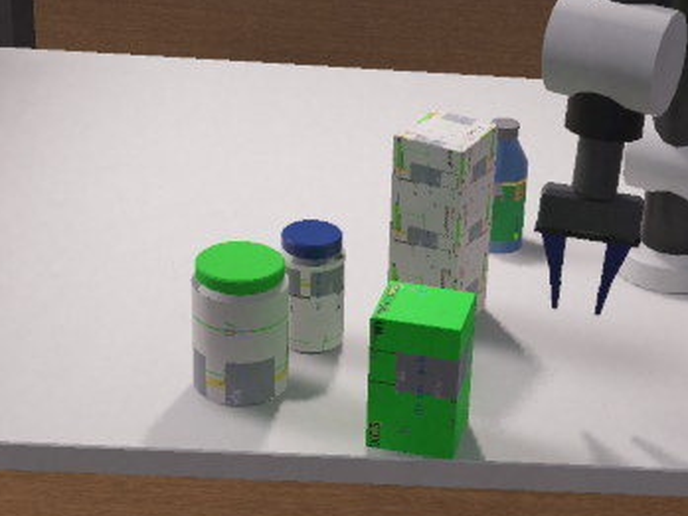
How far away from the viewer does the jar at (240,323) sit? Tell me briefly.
About 5.2 ft from the camera.
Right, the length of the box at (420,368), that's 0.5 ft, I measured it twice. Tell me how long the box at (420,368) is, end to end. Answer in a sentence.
No need to estimate: it's 0.5 ft.
